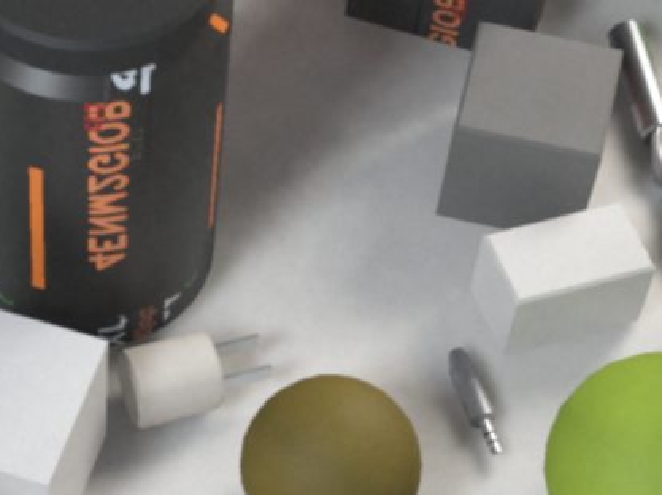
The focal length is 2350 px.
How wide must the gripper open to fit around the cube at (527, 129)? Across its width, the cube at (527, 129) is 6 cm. 6 cm
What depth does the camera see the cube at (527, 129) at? 95.6 cm
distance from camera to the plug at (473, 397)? 94.5 cm
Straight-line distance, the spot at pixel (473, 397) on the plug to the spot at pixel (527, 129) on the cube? 11.2 cm
